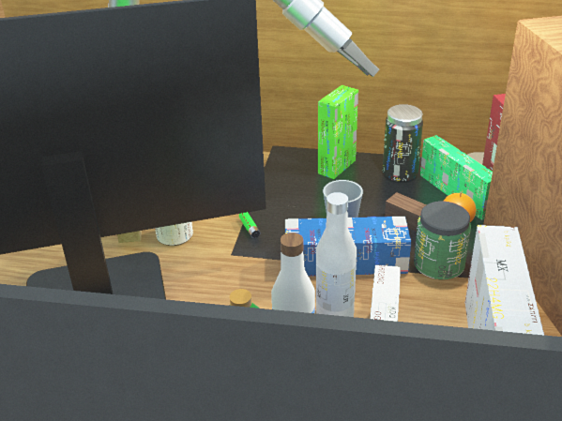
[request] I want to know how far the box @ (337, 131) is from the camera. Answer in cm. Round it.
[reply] In camera coordinates, the box @ (337, 131) has a depth of 139 cm.
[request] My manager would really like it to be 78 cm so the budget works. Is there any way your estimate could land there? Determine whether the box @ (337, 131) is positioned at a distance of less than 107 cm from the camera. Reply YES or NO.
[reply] NO
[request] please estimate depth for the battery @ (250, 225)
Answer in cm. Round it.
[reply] Seen from the camera, the battery @ (250, 225) lies at a depth of 131 cm.
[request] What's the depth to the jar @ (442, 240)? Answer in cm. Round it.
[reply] Relative to the camera, the jar @ (442, 240) sits at a depth of 114 cm.
